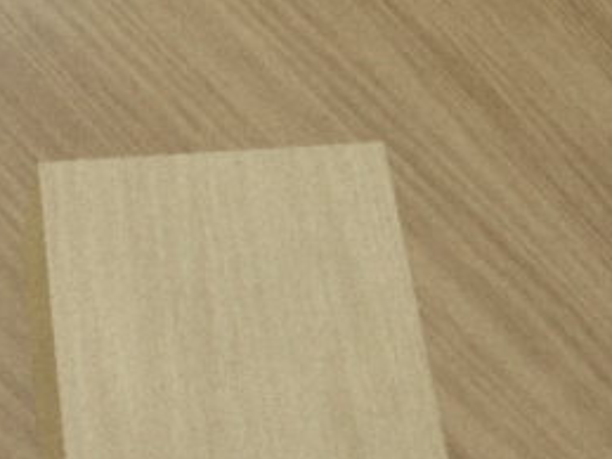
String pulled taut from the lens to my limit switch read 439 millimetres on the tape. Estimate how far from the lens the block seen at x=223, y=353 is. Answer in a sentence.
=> The camera is separated from the block seen at x=223, y=353 by 113 millimetres.
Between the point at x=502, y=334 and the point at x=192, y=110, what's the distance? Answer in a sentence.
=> Taking depth into account, the point at x=502, y=334 and the point at x=192, y=110 are 93 millimetres apart.
